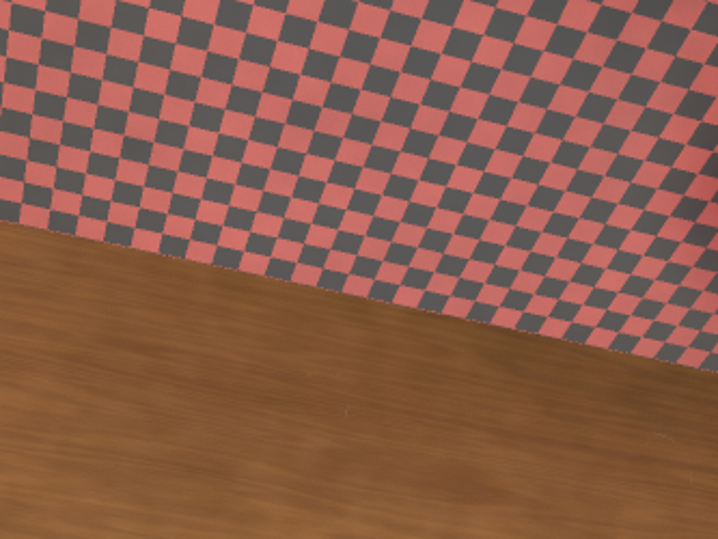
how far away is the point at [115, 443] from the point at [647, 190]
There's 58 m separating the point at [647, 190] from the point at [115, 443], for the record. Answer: It looks closer to 0.369 m, so I'd double-check that 58 m.
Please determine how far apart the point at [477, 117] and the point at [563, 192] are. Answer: About 0.046 m
